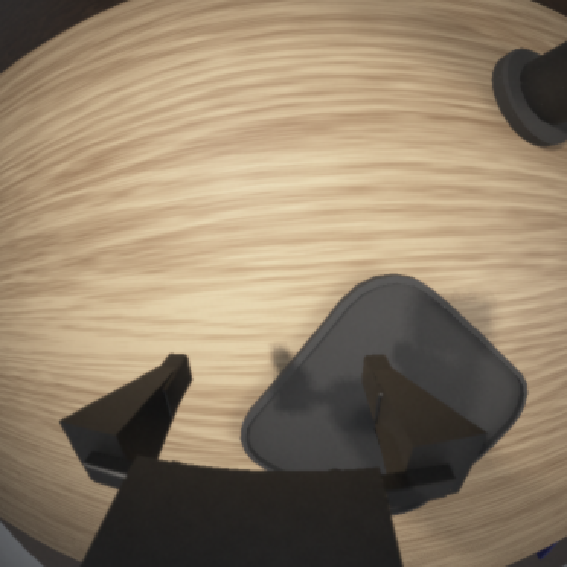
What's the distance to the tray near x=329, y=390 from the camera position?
about 23.7 centimetres
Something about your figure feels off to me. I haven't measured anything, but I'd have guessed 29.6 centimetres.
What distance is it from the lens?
about 23.7 centimetres
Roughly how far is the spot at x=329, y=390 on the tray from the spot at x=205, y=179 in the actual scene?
about 19.1 centimetres
